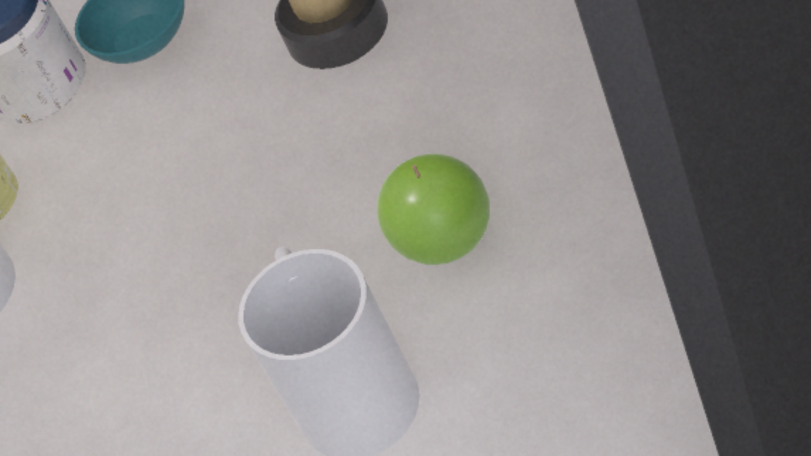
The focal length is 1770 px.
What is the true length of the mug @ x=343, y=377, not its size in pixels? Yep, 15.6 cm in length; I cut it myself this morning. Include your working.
Physical size ≈ 15.6 cm (from the question)
So the length is 15.6 cm.
